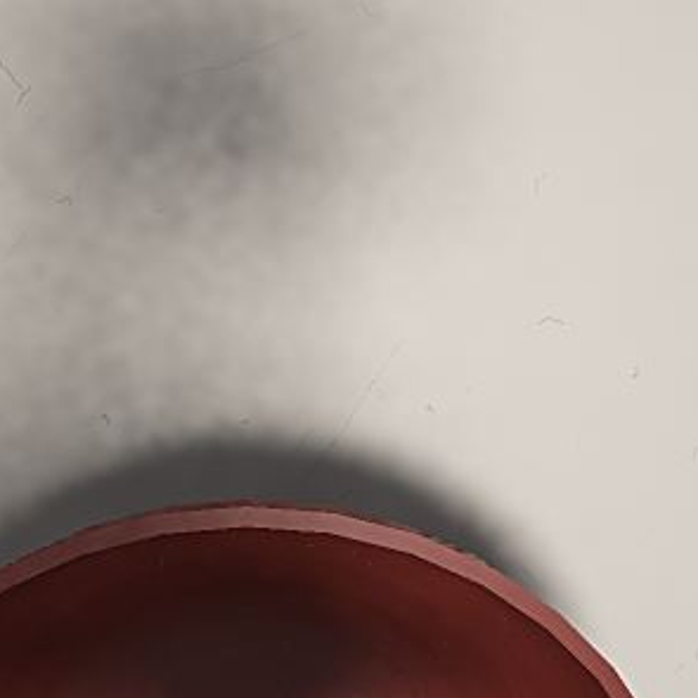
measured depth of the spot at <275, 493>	196 millimetres
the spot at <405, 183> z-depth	190 millimetres
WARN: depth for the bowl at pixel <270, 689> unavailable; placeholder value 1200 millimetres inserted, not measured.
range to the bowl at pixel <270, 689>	197 millimetres
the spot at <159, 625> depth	192 millimetres
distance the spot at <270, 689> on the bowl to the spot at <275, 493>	40 millimetres
